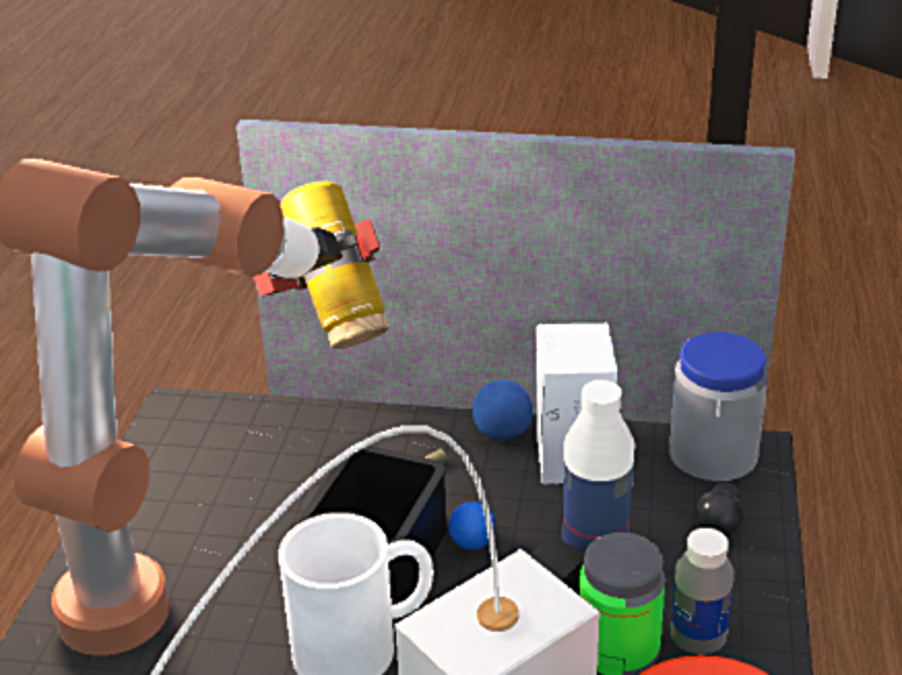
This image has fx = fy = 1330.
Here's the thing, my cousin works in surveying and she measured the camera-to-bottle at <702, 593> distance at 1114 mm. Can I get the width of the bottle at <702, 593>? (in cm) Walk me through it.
Distance: about 111.4 cm (as stated)
Opposite edges: (676, 588), (731, 593)
Apparent size = sqrt((731 - 676)^2 + (593 - 588)^2) = 55 px
Actual size = distance * apparent size / focal length = 111.4 * 55 / 1330 = 4.6 cm
